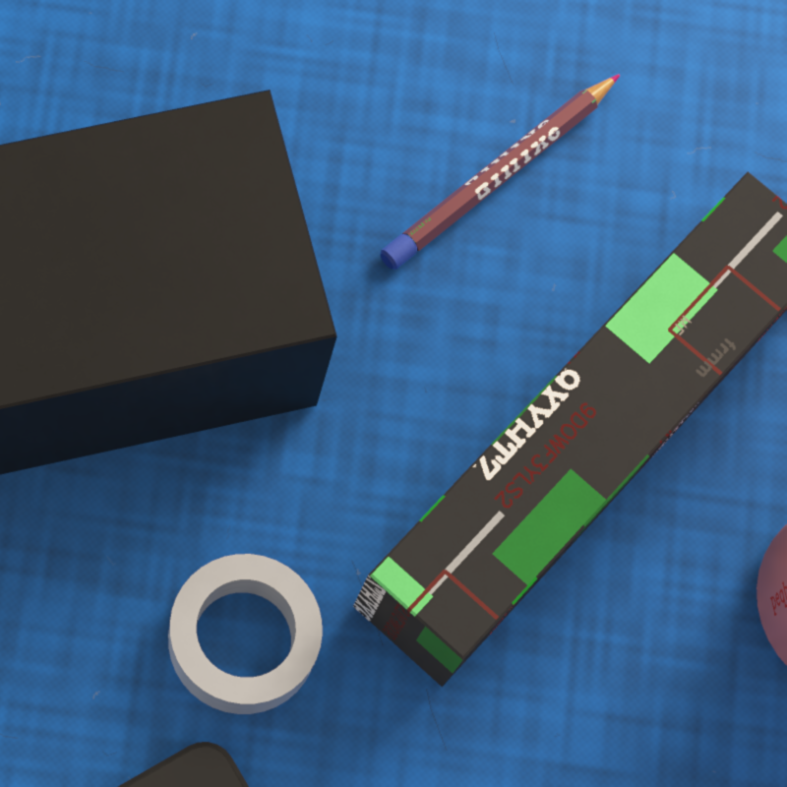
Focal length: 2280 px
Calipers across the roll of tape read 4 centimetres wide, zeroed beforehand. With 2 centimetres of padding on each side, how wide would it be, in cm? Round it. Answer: That would be 8 centimetres.
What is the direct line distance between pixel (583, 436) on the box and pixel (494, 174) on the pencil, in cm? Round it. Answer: It comes to 9 centimetres.
